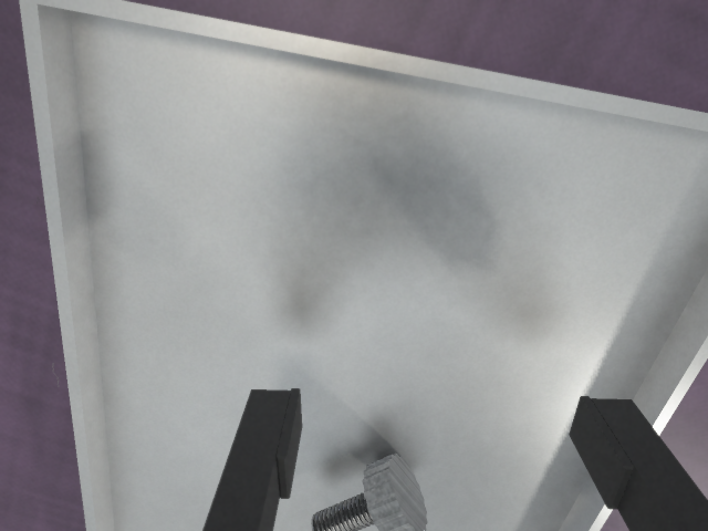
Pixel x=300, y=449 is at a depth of 0.151 m.
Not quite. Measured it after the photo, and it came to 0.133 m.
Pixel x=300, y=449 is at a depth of 0.133 m.
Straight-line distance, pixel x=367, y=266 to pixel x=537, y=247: 0.04 m.
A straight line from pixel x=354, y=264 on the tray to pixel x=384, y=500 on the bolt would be 0.063 m long.
